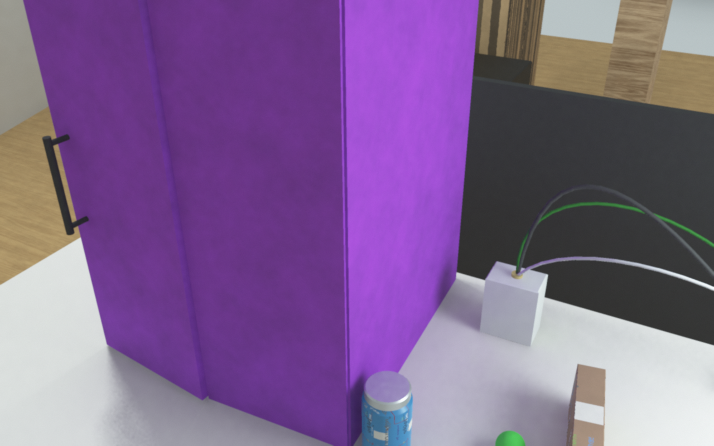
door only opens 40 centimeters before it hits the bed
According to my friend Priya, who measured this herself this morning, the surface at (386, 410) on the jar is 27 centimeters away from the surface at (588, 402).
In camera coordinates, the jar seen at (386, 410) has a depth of 87 centimeters.
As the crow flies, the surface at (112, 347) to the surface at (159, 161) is 43 centimeters.
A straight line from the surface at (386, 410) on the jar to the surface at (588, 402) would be 27 centimeters long.
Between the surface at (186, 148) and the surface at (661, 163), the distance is 91 centimeters.
